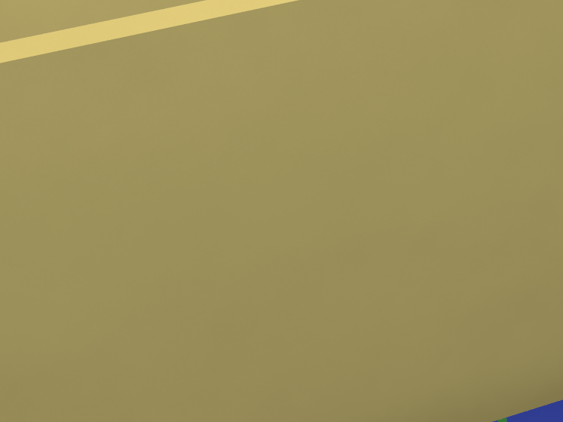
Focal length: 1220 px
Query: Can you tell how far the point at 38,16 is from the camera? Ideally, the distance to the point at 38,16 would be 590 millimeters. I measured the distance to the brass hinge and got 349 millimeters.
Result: 653 millimeters
